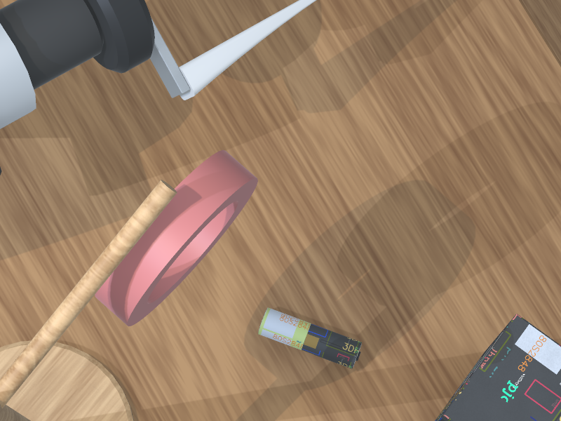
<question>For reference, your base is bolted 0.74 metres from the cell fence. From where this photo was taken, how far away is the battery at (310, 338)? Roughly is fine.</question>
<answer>1.5 metres</answer>
